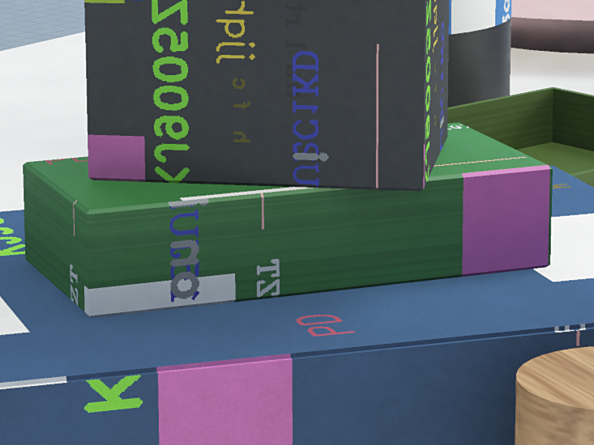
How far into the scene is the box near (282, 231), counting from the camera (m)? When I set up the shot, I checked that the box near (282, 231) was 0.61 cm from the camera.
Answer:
That 0.61 cm doesn't fit this picture. I'd estimate 0.607 metres.
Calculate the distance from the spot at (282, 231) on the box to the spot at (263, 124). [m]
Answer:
The distance is about 0.024 metres.
